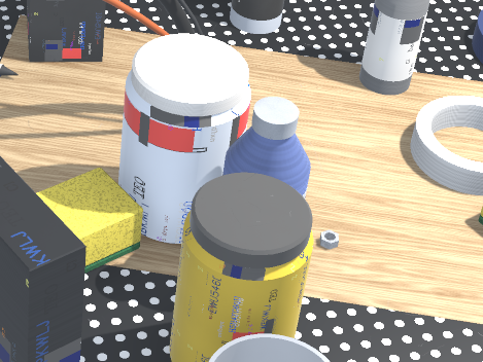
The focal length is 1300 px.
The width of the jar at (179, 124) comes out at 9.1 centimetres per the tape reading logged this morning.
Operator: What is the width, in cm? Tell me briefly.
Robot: 9.1 centimetres wide.
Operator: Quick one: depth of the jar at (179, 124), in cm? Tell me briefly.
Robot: That's 99.1 centimetres.
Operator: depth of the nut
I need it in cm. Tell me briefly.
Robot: The depth is 109.4 centimetres.
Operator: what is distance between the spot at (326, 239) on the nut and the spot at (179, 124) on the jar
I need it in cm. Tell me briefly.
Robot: 18.9 centimetres
